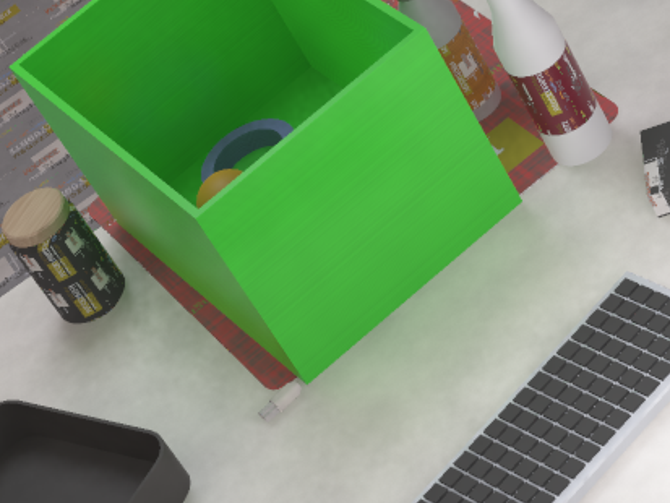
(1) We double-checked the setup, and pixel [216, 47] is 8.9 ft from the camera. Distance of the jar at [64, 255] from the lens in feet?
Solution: About 8.5 ft
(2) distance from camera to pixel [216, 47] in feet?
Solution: 8.9 ft
